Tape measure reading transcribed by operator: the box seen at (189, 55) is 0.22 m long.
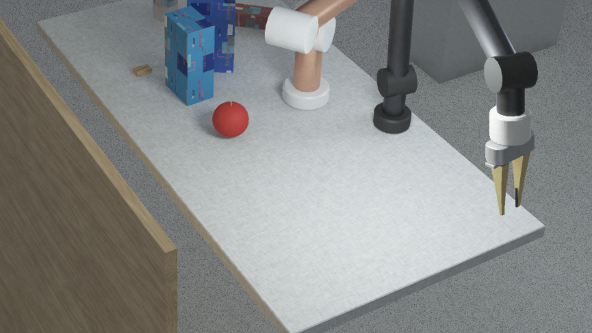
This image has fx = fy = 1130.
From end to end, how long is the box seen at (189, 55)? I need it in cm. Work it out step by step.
Real size = 22.0 cm (given)
Answer: 22.0 cm
